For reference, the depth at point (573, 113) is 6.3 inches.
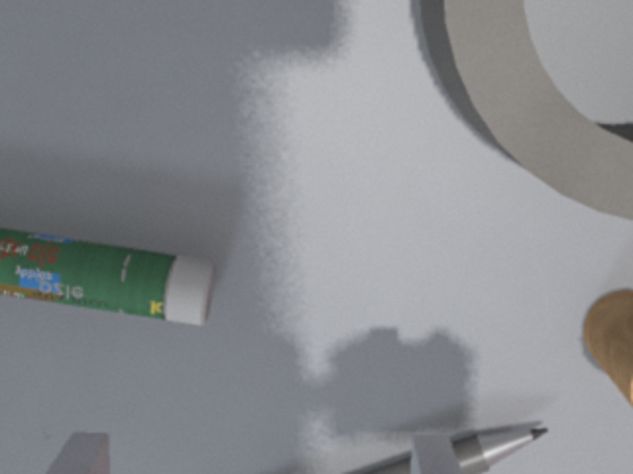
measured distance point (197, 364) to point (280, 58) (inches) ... 3.4
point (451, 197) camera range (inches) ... 8.3
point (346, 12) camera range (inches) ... 7.8
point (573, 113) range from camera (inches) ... 6.3
